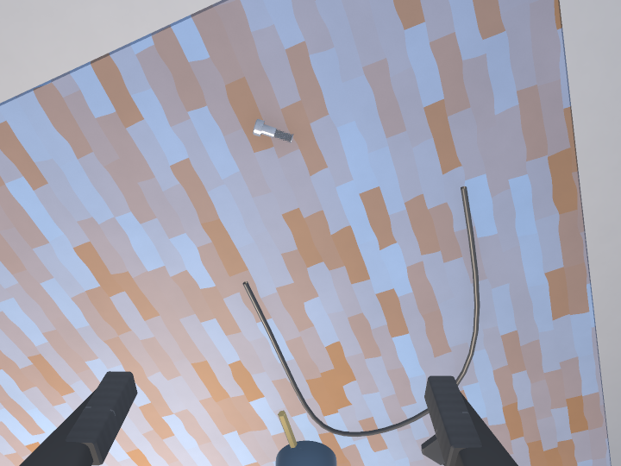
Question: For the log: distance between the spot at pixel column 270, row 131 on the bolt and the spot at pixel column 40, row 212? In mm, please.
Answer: ~214 millimeters

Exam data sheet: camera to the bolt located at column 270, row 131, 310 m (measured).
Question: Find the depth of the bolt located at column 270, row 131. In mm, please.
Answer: About 307 millimeters, going by the photo. Is 310 m a typo?

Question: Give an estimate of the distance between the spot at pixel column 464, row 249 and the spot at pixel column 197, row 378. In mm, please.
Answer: ~301 millimeters

